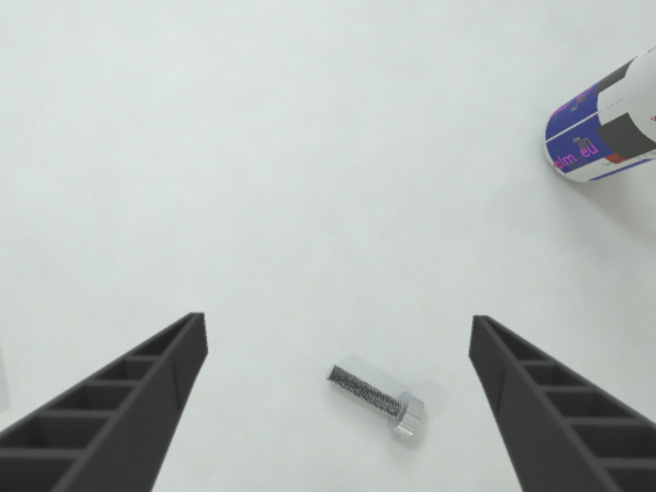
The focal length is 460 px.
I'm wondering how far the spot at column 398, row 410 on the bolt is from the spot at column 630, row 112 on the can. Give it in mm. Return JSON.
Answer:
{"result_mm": 192}
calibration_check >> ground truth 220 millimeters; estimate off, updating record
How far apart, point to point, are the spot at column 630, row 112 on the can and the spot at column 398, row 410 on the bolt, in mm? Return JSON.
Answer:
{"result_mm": 220}
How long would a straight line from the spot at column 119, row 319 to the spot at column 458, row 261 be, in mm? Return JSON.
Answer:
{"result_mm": 230}
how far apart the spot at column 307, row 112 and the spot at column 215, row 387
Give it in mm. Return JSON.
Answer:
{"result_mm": 196}
